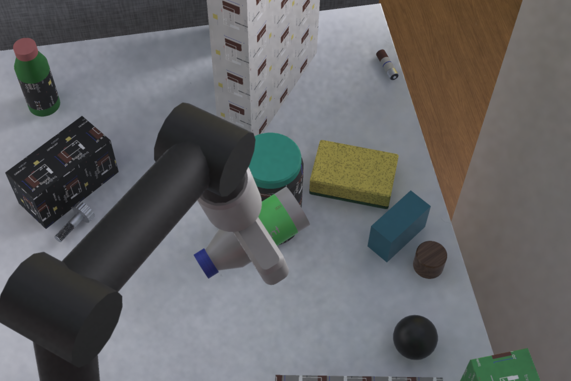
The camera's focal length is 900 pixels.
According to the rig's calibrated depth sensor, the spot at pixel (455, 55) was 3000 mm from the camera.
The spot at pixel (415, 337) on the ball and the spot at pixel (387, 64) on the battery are 557 mm apart.
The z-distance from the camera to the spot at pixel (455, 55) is 3000 mm.
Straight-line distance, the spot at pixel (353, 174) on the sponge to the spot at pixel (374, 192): 47 mm.
